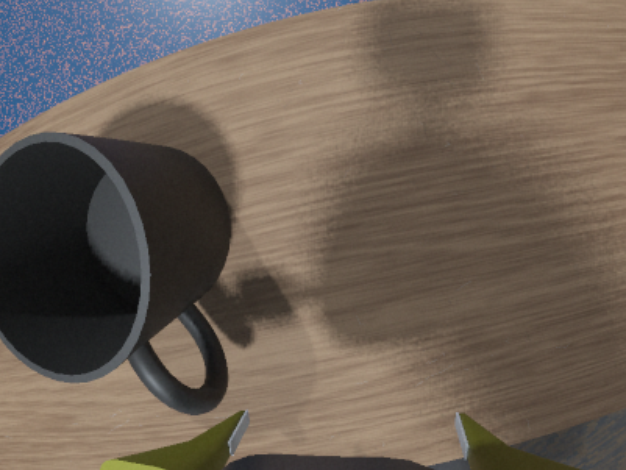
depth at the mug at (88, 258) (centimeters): 20
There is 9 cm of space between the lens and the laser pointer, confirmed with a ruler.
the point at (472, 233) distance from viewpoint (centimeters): 18
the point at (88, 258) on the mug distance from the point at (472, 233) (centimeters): 19
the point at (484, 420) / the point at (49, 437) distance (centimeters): 28
